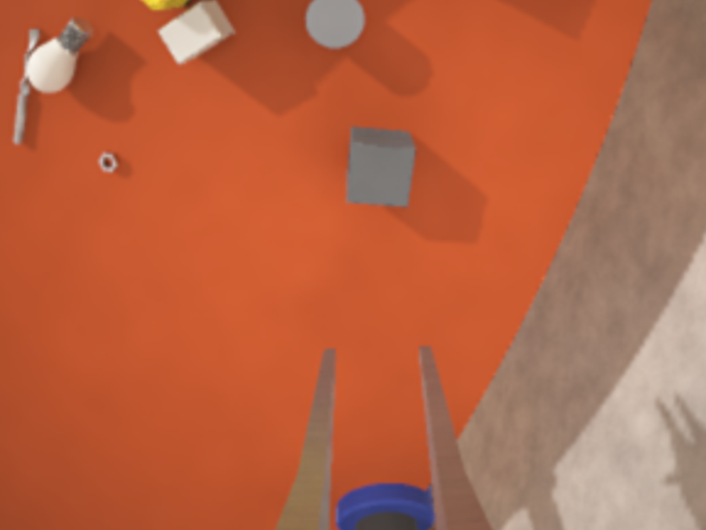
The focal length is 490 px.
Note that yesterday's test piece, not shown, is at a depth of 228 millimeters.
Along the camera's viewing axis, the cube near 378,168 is 218 millimeters out.
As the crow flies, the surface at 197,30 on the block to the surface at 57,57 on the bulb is 78 millimeters.
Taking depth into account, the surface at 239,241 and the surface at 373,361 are 120 millimeters apart.
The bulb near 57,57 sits 193 millimeters from the camera.
